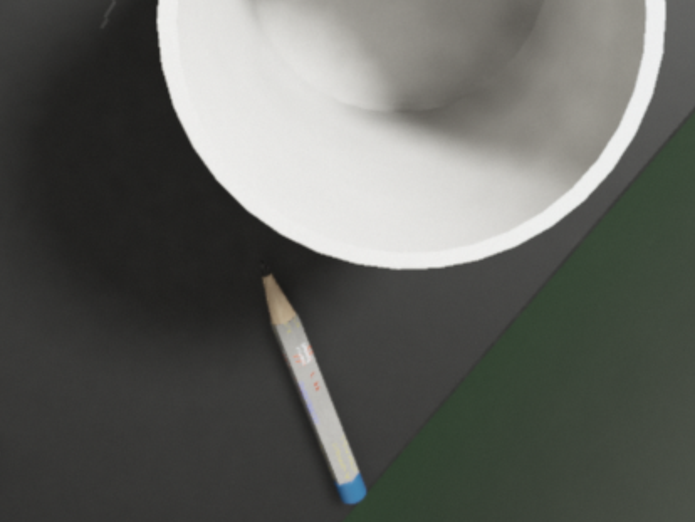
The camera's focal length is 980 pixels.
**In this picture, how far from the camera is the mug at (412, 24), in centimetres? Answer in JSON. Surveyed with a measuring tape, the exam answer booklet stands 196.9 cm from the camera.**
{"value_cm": 25.8}

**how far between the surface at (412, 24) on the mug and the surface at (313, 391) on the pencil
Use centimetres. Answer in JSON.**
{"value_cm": 11.3}

